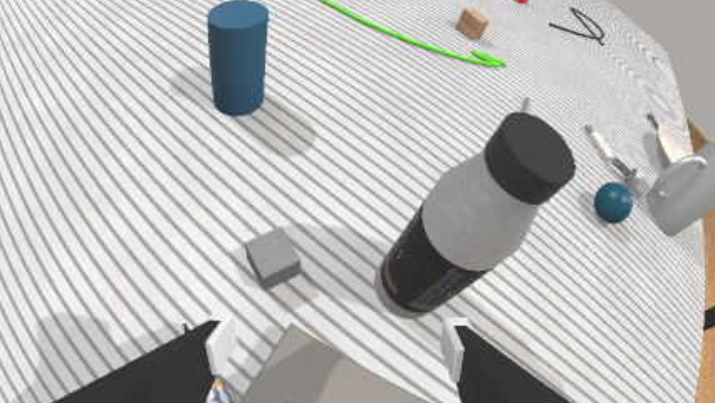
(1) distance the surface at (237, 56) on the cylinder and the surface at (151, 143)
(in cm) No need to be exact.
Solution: ~9 cm
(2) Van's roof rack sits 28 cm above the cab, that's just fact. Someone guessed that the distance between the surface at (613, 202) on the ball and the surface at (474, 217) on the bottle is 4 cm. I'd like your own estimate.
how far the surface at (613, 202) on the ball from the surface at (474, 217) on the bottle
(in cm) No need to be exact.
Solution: ~24 cm
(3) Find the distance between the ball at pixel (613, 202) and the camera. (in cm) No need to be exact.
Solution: ~27 cm
